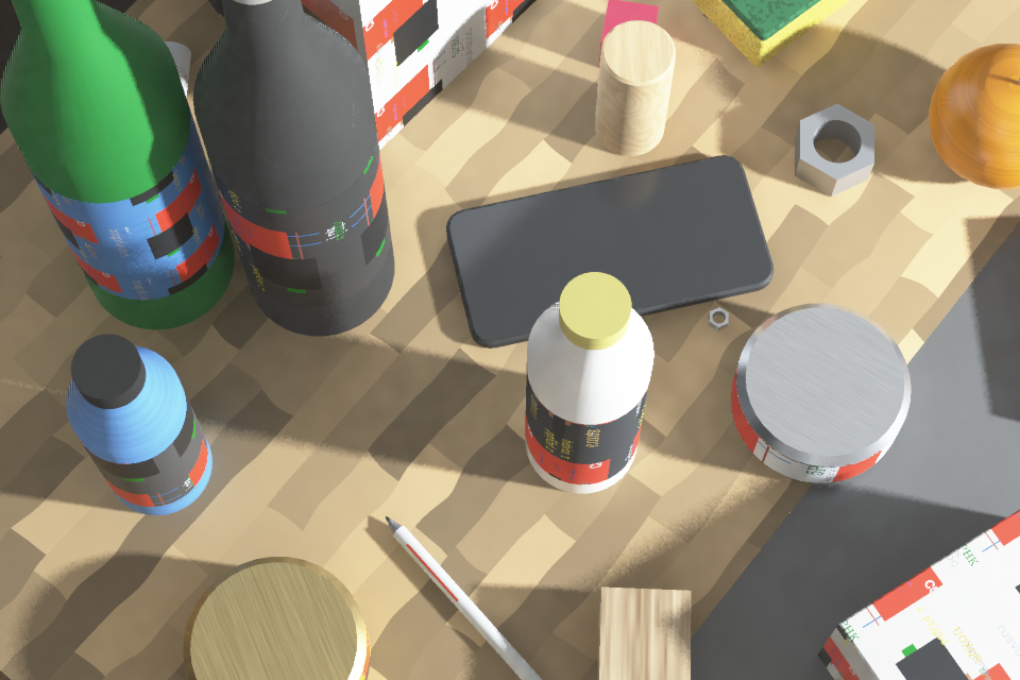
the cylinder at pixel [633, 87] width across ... 3.6 cm
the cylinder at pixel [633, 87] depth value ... 96.2 cm
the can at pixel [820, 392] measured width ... 8.4 cm
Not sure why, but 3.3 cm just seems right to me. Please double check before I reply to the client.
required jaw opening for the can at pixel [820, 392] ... 8.4 cm
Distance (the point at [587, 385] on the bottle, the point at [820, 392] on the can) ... 16 cm
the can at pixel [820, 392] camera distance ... 94.7 cm
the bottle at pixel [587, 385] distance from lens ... 83.9 cm
